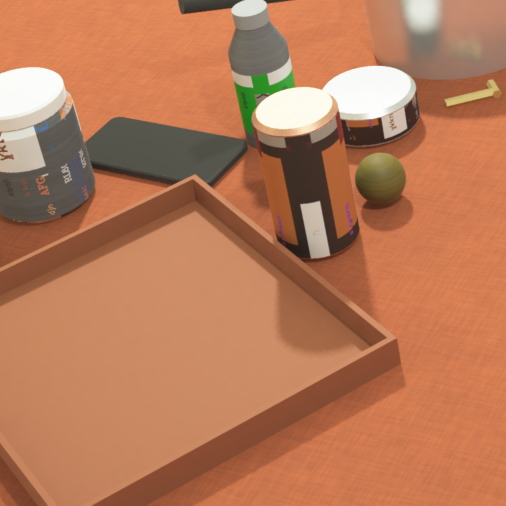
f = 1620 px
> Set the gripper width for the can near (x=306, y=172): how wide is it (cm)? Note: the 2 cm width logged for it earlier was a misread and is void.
6 cm
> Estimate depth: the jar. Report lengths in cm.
132 cm
